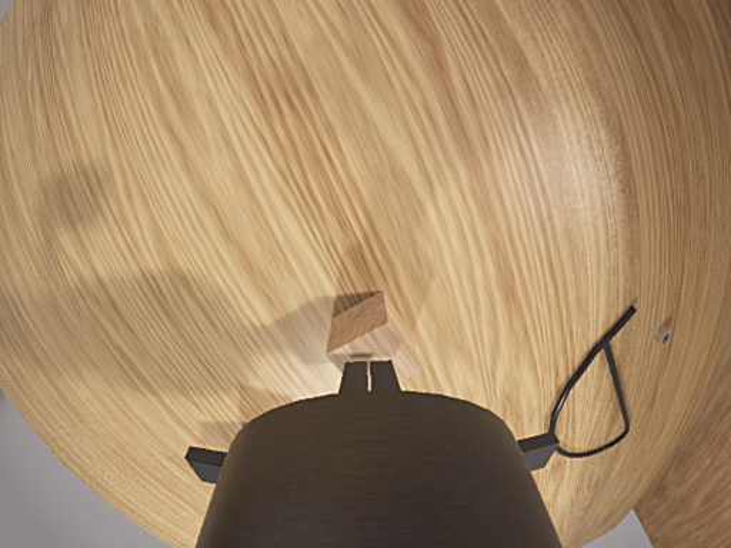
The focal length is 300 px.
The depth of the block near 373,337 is 12.5 cm.
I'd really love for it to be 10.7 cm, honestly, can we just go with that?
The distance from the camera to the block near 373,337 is 12.5 cm.
